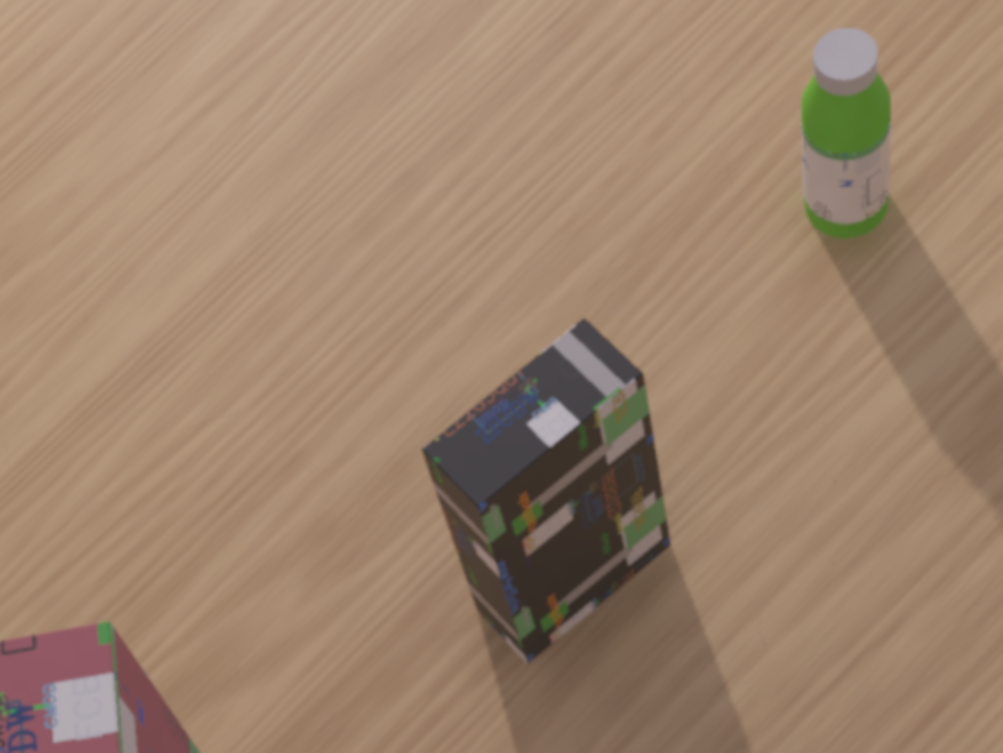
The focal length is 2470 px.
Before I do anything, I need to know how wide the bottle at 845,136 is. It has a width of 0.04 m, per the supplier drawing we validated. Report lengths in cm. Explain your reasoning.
Actual size ≈ 4.0 cm (as stated)
No estimate is needed, so the answer is 4.0 cm.
